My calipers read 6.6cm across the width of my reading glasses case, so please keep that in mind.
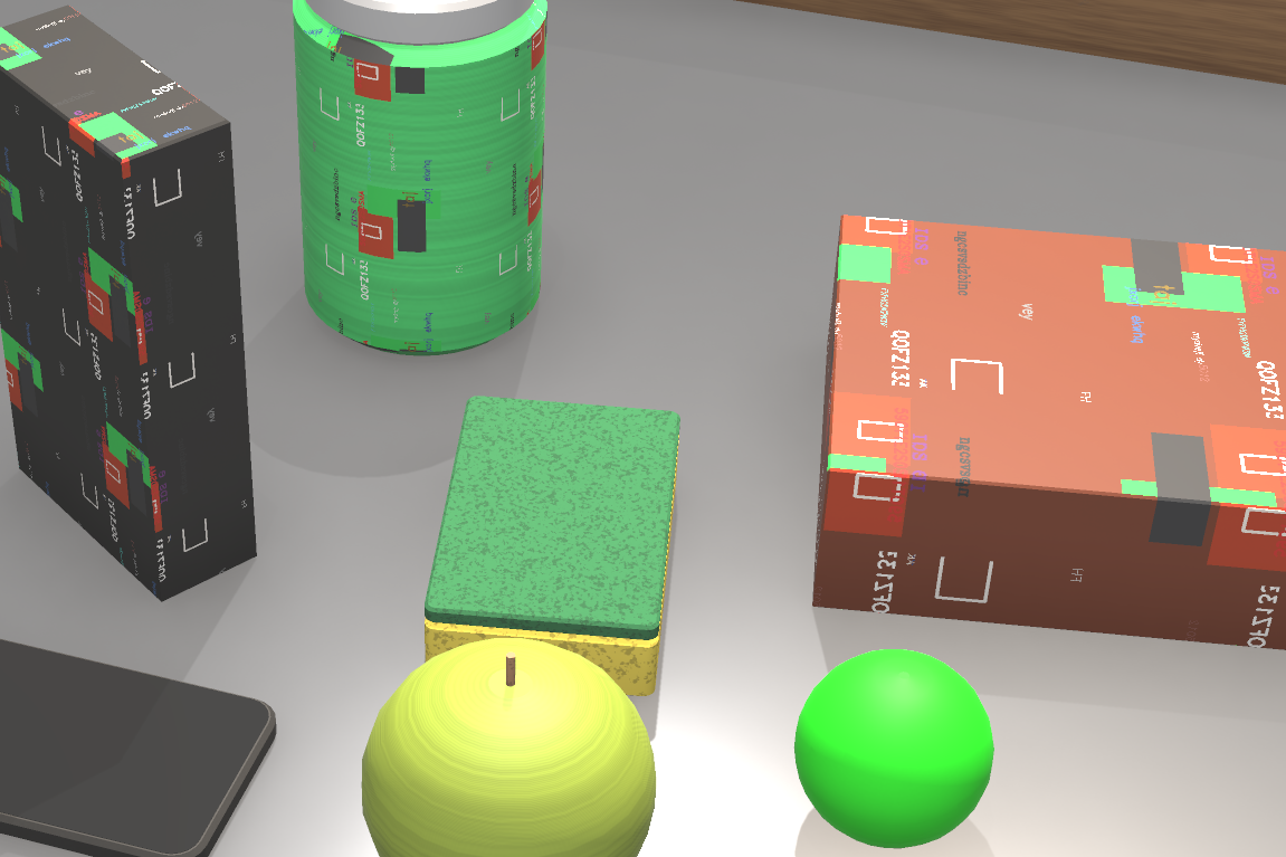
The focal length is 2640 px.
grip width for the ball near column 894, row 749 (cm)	5.5
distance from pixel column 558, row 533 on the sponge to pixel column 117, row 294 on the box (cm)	15.6
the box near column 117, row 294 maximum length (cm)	18.2
